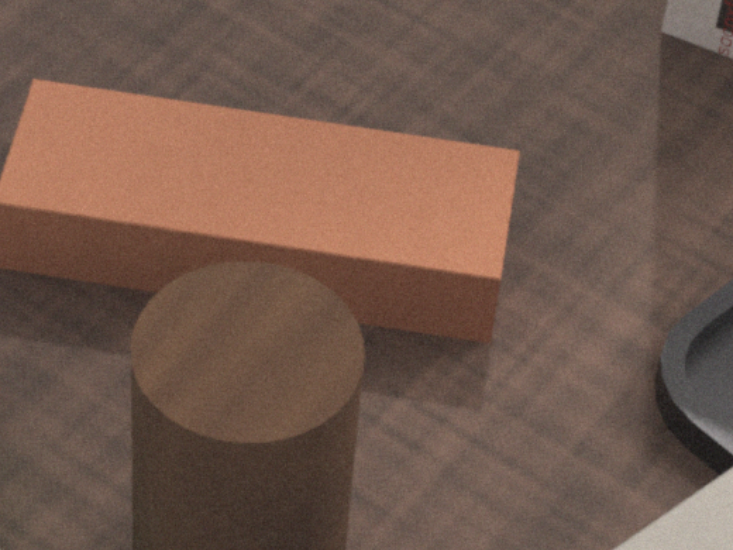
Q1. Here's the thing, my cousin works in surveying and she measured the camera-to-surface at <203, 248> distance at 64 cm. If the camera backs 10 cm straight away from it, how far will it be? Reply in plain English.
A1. That comes to 74 cm.

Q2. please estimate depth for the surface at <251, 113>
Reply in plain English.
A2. 66.4 cm from the camera.

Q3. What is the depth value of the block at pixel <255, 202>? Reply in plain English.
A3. The camera is 64.4 cm from the block at pixel <255, 202>.

